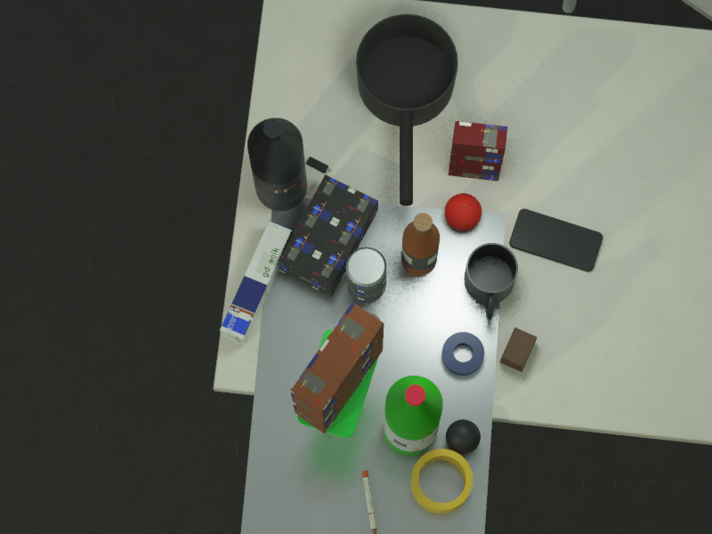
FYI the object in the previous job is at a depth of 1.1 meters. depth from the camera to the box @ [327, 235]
3.25 meters.
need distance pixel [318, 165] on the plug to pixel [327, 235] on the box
0.15 meters.
